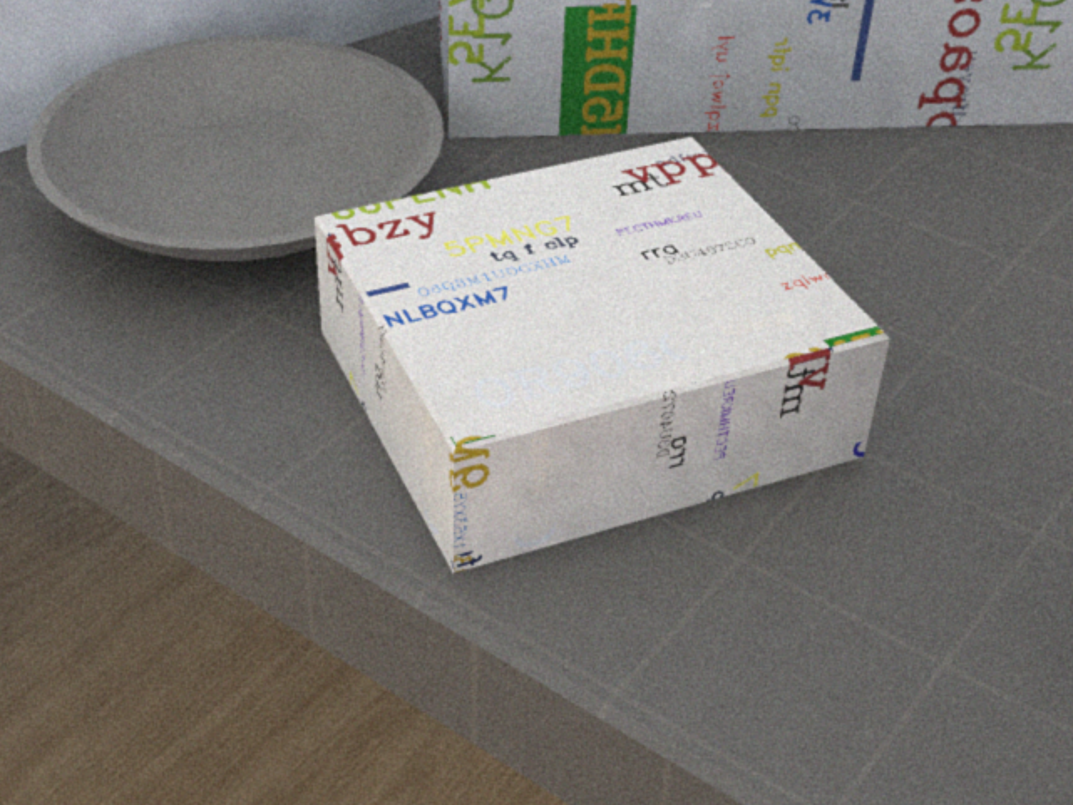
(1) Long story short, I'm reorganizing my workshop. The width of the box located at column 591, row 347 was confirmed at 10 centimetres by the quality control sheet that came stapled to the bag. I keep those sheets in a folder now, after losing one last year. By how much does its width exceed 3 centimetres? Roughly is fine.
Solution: 7 centimetres.
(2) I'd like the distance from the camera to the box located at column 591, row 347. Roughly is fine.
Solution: ~31 centimetres.
